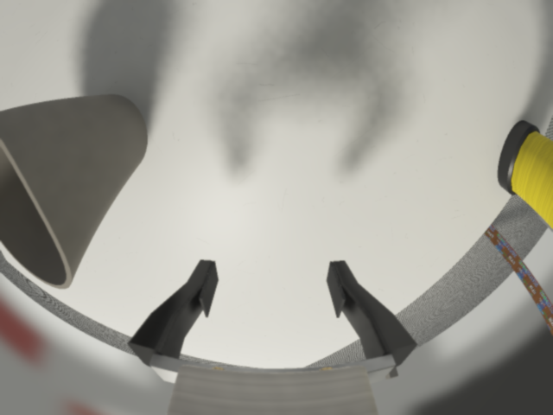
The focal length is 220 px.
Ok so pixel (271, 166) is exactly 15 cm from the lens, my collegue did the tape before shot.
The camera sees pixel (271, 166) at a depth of 15 cm.
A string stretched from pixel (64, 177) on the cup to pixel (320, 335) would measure 39.1 cm.
